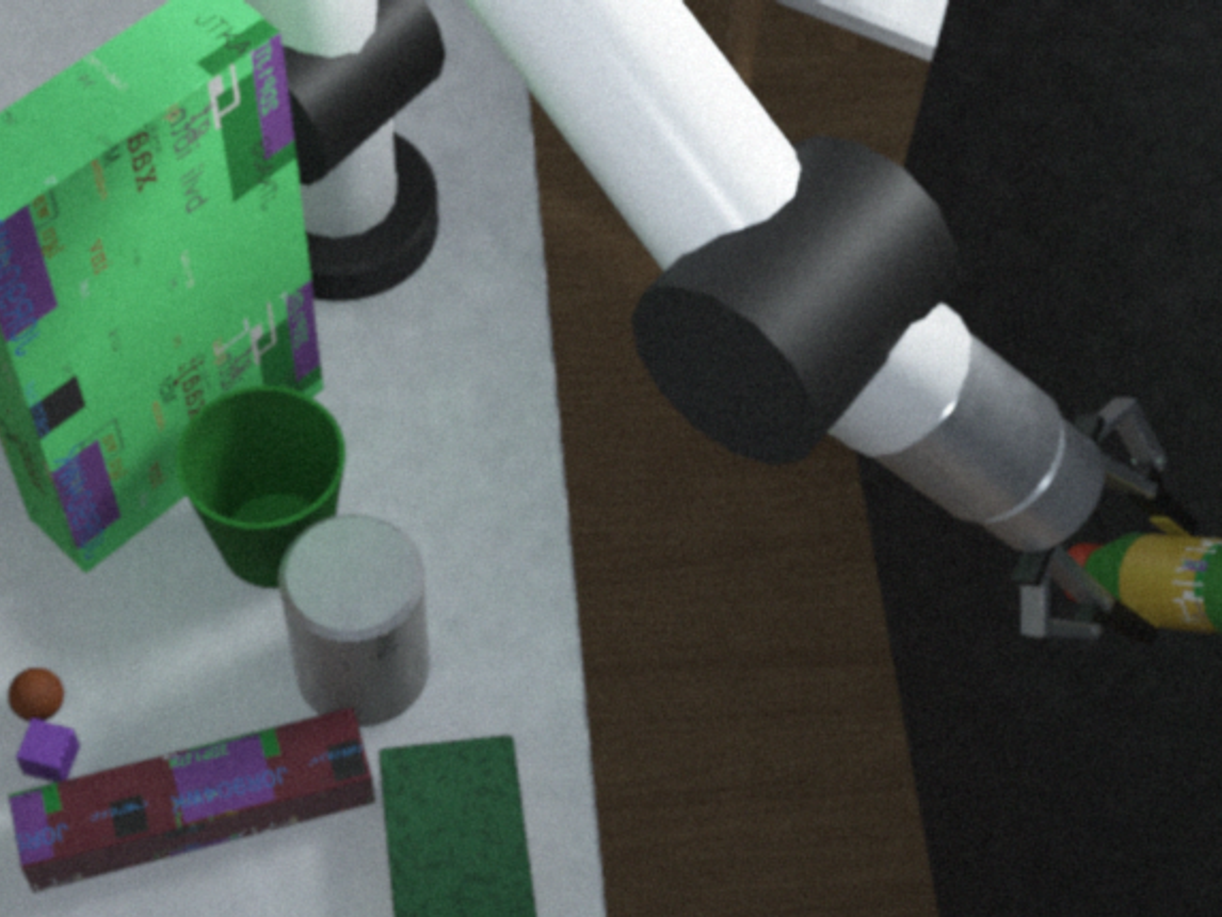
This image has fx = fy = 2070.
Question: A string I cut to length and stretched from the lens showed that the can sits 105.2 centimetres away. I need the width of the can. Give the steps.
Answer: Distance from the camera = 105.2 cm (as stated)
Edges: (286, 624), (424, 616)
Apparent span = sqrt((424 - 286)^2 + (624 - 616)^2) = 138 px
True span = distance from the camera * apparent span / focal length = 105.2 * 138 / 2070 = 7.0 cm
